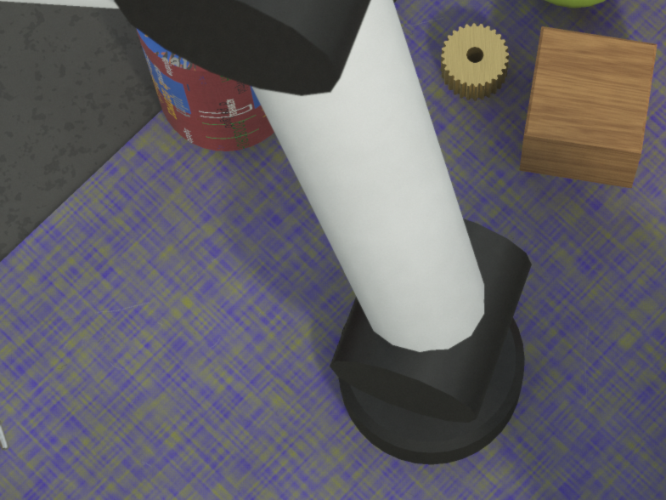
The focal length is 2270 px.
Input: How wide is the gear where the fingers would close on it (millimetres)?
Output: around 31 mm
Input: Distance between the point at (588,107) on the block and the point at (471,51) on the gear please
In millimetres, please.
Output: around 77 mm
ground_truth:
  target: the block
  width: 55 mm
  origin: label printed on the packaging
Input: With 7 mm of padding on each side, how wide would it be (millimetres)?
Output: 69 mm
